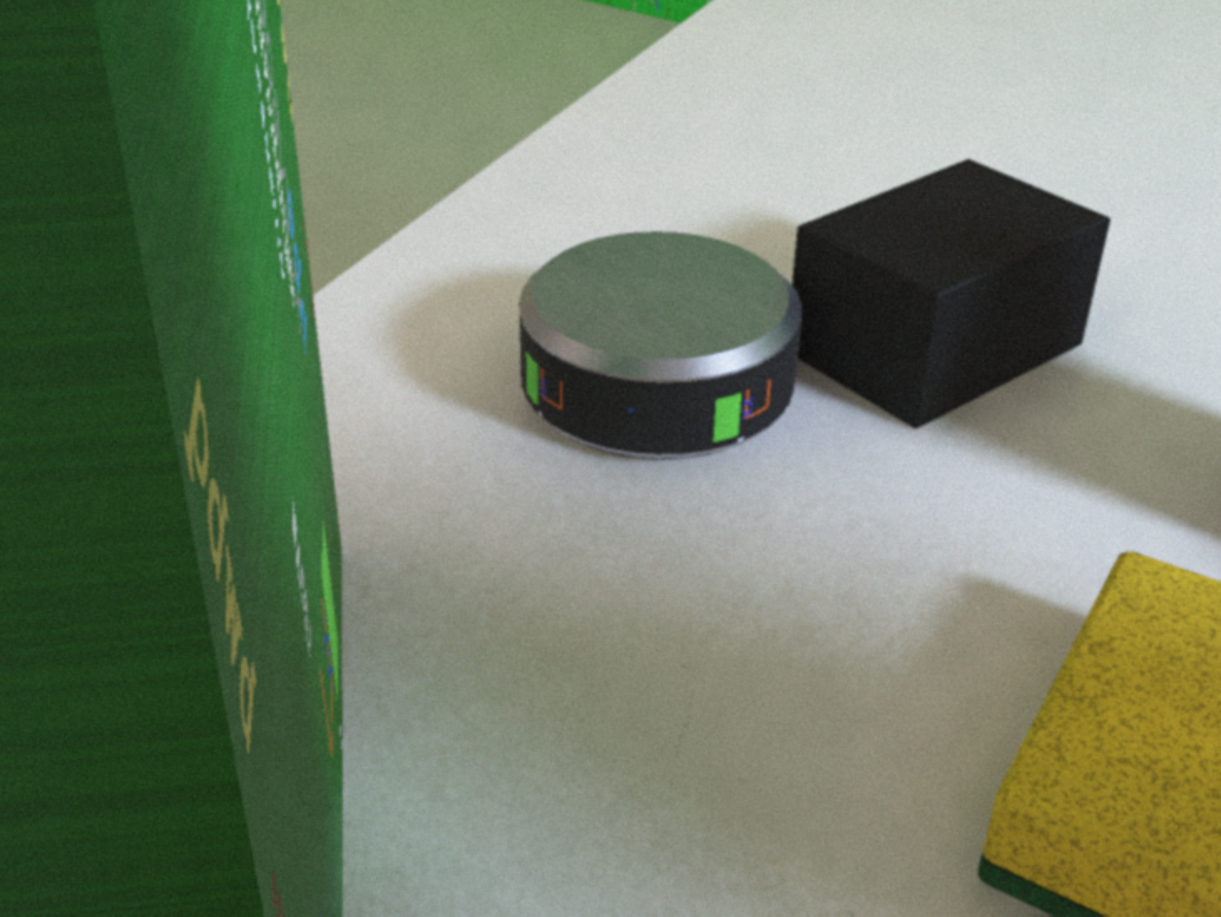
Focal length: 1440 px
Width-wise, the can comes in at 81 mm.
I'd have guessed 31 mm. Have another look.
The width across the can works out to 81 mm.
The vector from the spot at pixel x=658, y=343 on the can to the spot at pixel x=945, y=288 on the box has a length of 83 mm.
